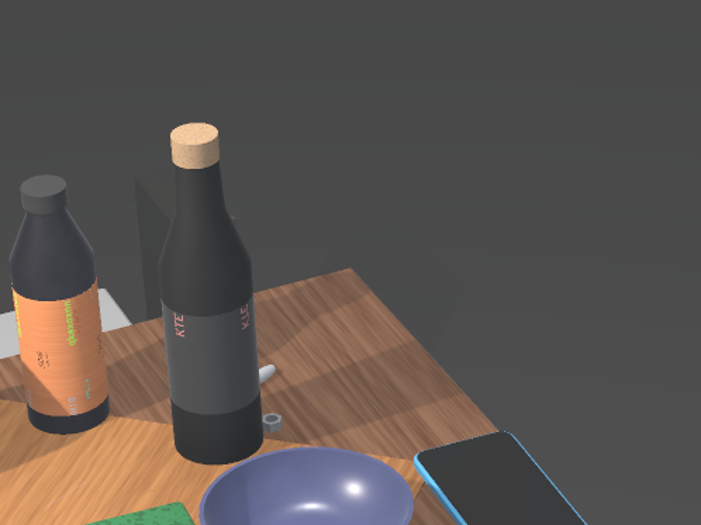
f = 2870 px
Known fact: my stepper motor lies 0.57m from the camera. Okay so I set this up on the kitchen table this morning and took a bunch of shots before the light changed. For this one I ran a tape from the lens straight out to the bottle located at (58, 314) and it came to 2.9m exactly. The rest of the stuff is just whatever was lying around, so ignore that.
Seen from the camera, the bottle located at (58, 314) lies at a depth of 2.9m.
